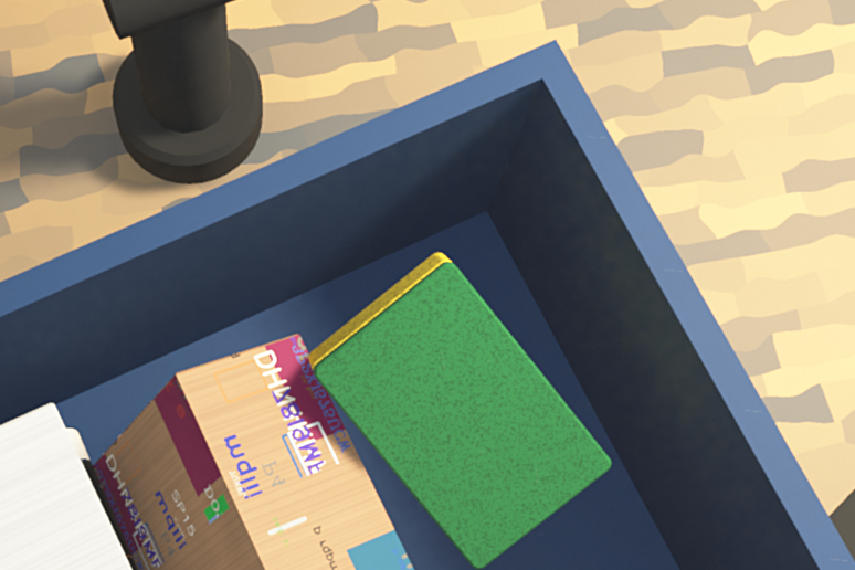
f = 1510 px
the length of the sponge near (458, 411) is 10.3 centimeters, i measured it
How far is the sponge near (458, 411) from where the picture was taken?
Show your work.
True size = 10.3 cm (from the question)
Endpoints: (372, 304), (543, 519)
Apparent size = √((543 - 372)² + (519 - 304)²) = 275 px
Distance from the camera = focal length · true size / apparent size = 1510 · 10.3 / 275 = 56.6 cm
